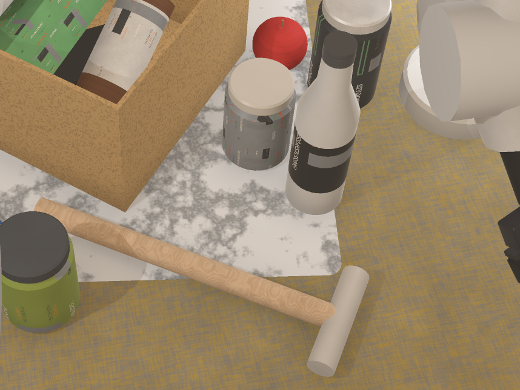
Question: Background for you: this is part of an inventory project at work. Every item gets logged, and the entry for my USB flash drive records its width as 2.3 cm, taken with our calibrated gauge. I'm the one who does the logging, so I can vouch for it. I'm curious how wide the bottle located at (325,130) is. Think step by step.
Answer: Depth: about 102.0 cm
Edge pixels: (296, 116), (356, 129)
Apparent span = sqrt((356 - 296)^2 + (129 - 116)^2) = 61 px
Focal length: about 1080 px
Actual span = depth * apparent span / focal length = 102.0 * 61 / 1080 = 5.8 cm
